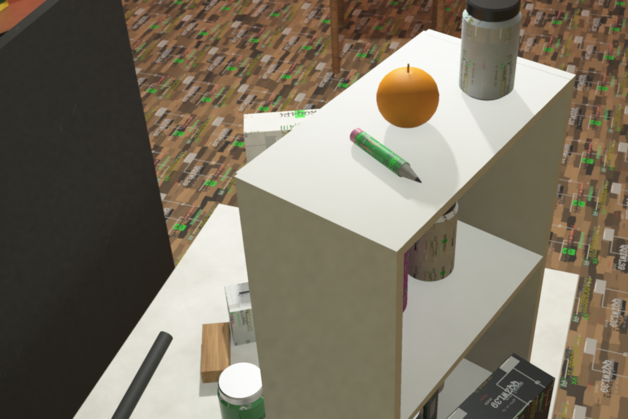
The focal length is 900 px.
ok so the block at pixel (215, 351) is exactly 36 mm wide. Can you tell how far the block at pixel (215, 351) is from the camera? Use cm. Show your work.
Real span: about 3.6 cm (your figure)
Endpoints: (201, 352), (230, 352)
Apparent span = 230 - 201 = 29 px
Distance = focal length * real span / apparent span = 900 * 3.6 / 29 = 111.7 cm
